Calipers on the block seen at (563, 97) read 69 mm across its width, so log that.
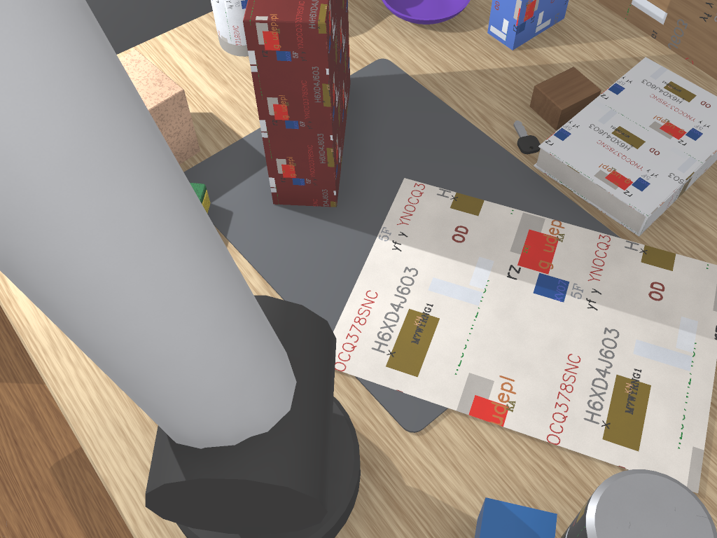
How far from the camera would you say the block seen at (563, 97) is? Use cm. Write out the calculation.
True span = 6.9 cm (from the question)
Endpoints: (538, 114), (584, 76)
Span in pixels = √((584 − 538)² + (114 − 76)²) = 60 px
Focal length ≈ 770 px
Distance from the camera = focal length × true span ÷ span in pixels = 770 × 6.9 ÷ 60 = 88.5 cm
